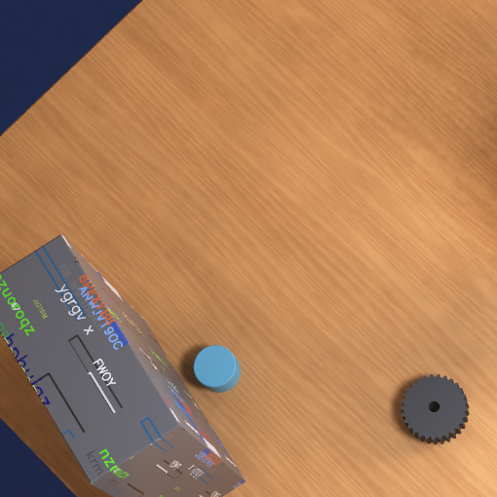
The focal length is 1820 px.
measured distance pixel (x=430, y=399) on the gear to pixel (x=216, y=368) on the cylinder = 0.15 metres
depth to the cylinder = 1.28 metres
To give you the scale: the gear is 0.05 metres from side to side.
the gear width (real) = 0.05 metres
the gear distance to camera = 1.35 metres
